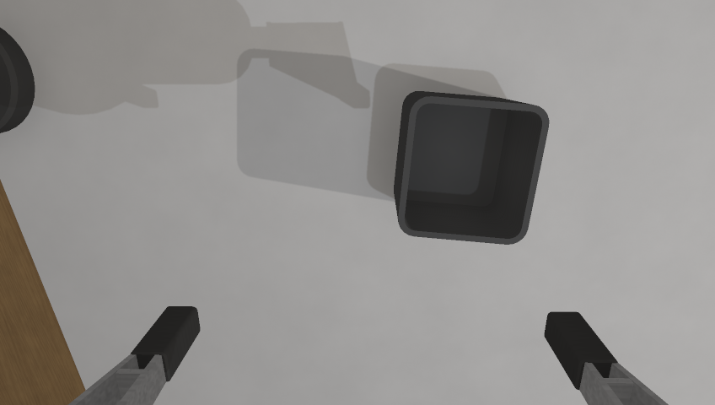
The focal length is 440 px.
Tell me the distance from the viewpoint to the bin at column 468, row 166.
Roughly 347 millimeters.
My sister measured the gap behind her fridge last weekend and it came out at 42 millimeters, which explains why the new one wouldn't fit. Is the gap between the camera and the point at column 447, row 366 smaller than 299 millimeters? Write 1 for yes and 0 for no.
0
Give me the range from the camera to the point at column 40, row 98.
Roughly 348 millimeters.
